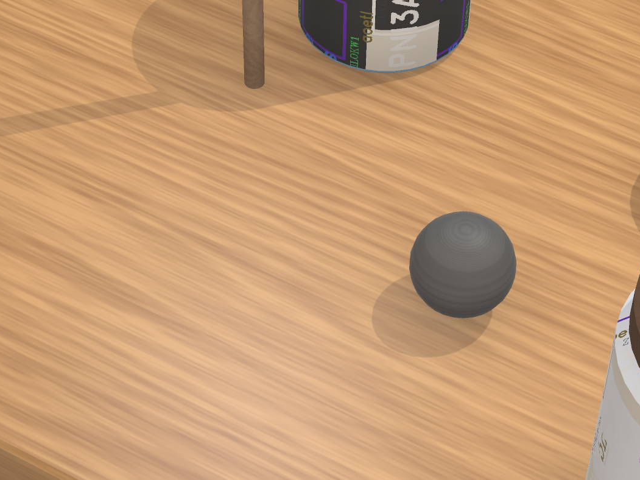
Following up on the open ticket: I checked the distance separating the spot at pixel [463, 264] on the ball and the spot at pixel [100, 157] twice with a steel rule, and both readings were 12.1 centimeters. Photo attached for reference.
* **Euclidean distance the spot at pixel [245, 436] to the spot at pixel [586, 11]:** 19.4 centimeters
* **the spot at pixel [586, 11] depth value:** 59.8 centimeters
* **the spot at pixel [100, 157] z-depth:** 55.4 centimeters
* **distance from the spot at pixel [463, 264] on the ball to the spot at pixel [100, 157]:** 12.1 centimeters
